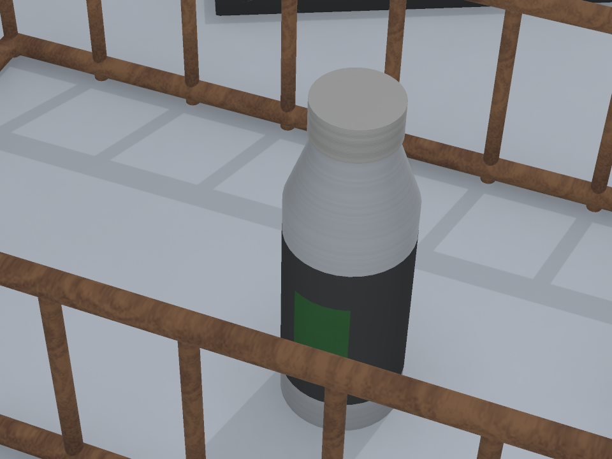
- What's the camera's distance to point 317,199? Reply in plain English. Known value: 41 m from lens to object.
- It looks closer to 41.3 centimeters, so I'd double-check that 41 m.
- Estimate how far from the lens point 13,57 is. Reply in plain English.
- Depth: 63.2 centimeters.
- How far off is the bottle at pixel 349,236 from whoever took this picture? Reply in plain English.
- About 41.4 centimeters.
